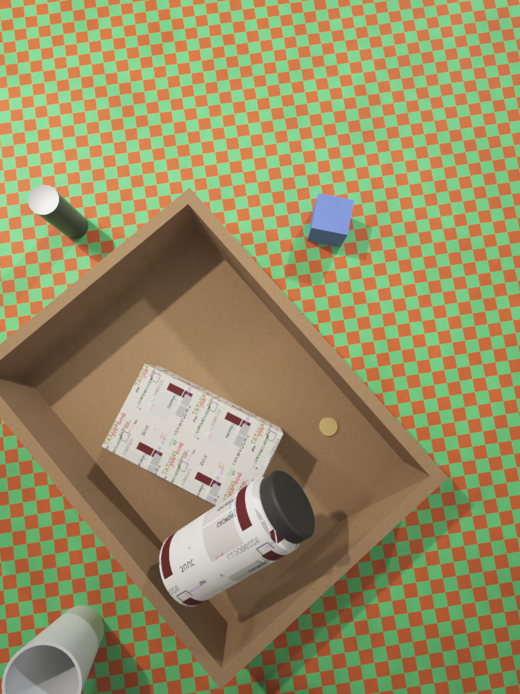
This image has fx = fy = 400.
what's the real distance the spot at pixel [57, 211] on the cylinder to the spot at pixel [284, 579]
about 473 mm
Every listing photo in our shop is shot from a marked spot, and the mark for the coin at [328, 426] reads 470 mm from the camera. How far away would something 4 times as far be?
1880 mm
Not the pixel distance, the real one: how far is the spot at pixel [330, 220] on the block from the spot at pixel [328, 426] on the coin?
about 240 mm
